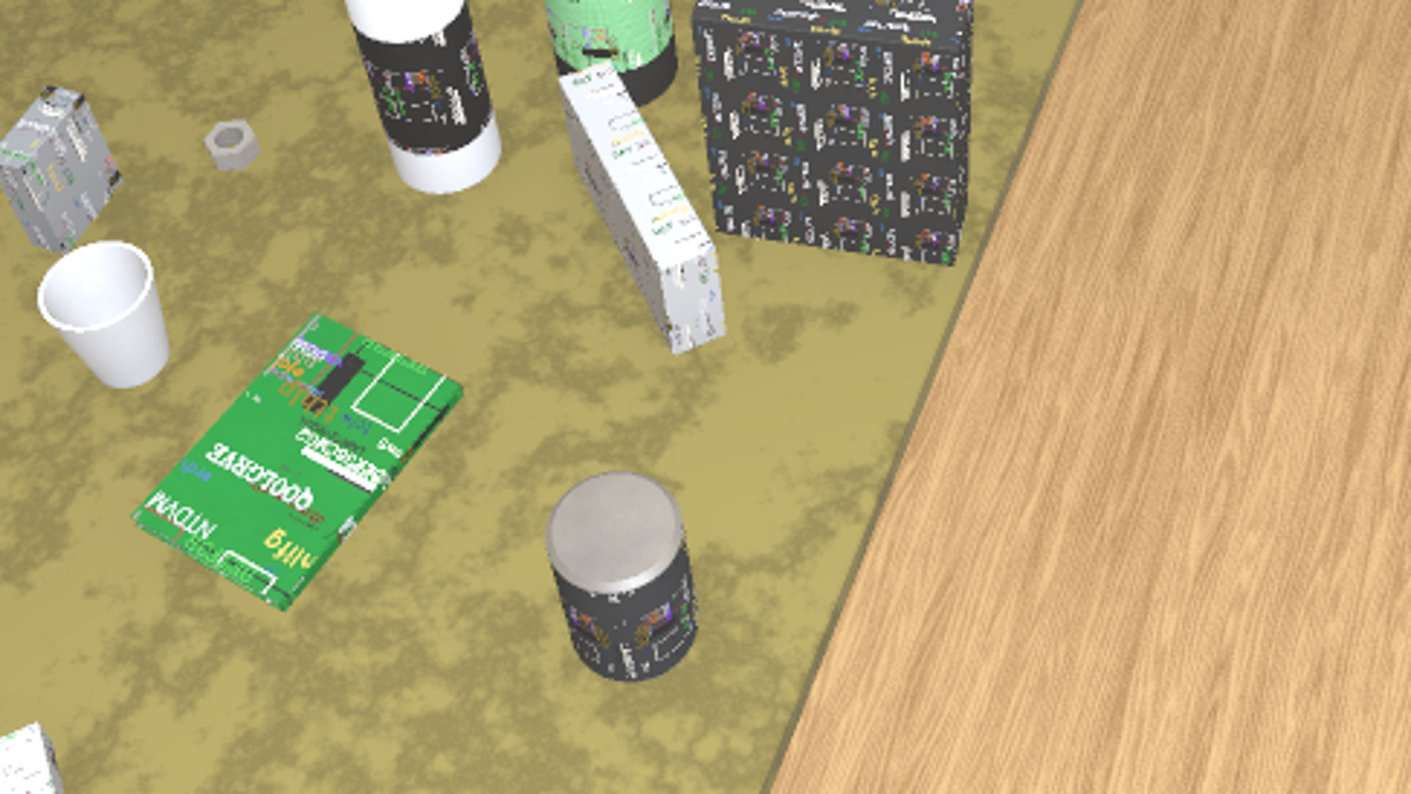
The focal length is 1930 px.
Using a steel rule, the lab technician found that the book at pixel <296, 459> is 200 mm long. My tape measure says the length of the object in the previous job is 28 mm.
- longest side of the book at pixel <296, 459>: 200 mm
